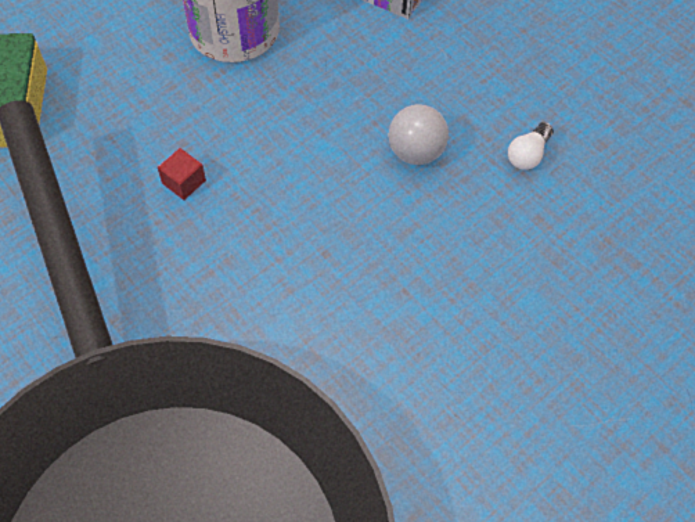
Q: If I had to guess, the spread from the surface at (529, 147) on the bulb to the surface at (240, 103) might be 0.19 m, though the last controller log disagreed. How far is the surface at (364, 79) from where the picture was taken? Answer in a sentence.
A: The camera is separated from the surface at (364, 79) by 0.647 m.
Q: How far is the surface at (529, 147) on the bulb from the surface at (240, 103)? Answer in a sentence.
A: The direct distance between the surface at (529, 147) on the bulb and the surface at (240, 103) works out to 0.204 m.
